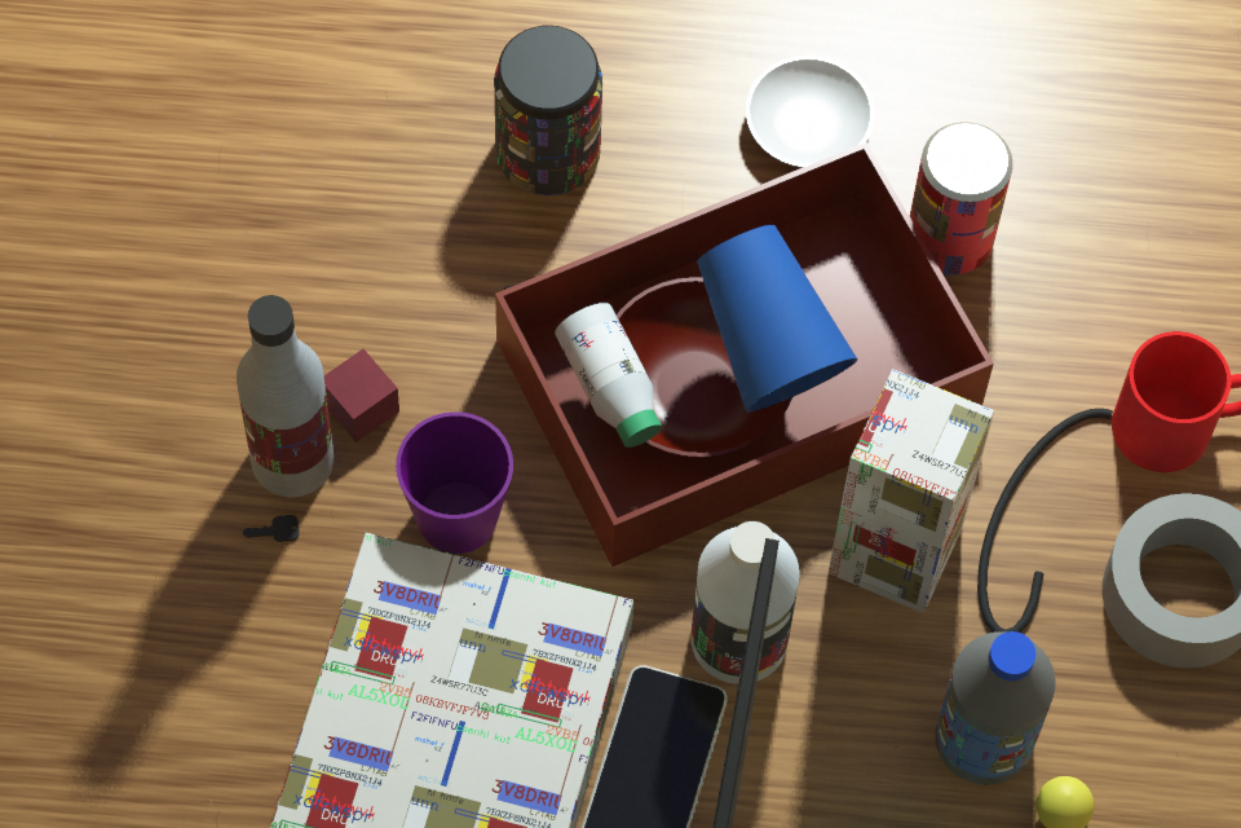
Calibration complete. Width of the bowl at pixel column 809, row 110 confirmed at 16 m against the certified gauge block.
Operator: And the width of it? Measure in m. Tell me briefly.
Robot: About 0.09 m, going by the photo. Is 16 m a typo?
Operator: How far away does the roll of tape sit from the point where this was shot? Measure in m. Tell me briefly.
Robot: Somewhere near 2.42 m.
